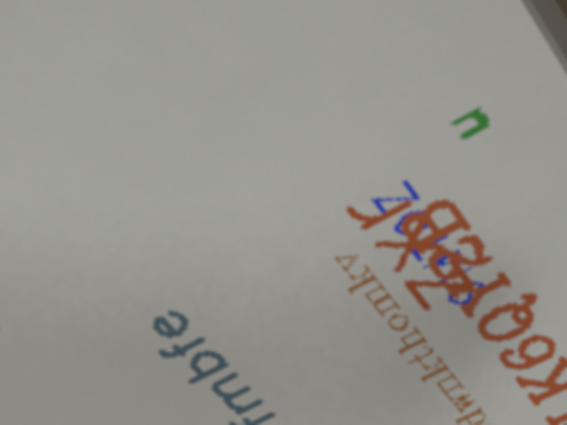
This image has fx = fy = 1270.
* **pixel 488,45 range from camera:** 148 mm
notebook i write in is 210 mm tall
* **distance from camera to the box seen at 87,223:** 161 mm
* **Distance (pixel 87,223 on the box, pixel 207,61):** 28 mm
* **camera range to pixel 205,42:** 147 mm
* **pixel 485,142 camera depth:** 156 mm
